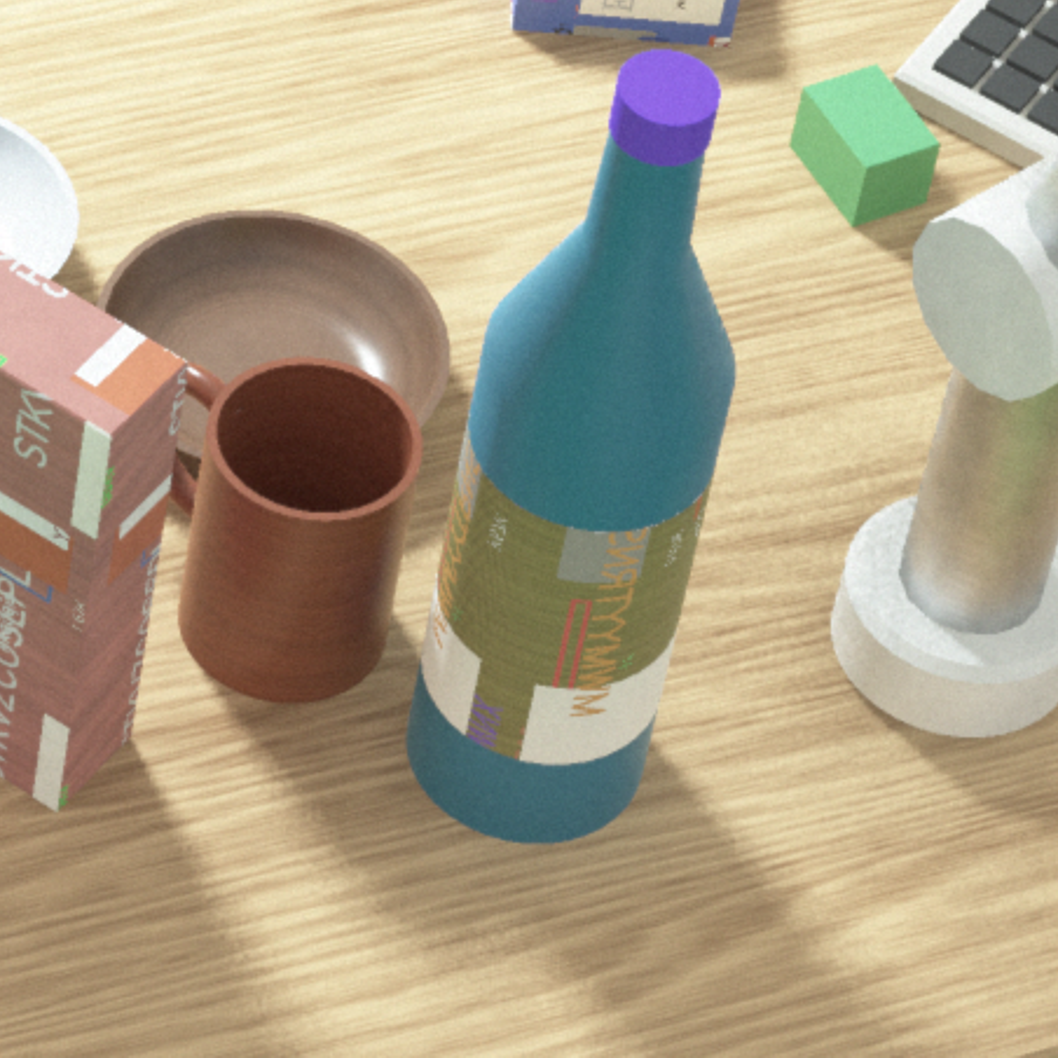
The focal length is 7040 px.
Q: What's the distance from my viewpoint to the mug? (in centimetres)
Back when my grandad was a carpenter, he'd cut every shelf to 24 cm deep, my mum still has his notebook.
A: 217 cm
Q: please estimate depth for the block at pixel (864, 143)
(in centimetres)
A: 239 cm
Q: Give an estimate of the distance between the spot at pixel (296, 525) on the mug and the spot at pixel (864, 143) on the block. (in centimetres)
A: 32 cm
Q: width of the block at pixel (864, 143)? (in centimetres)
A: 4 cm
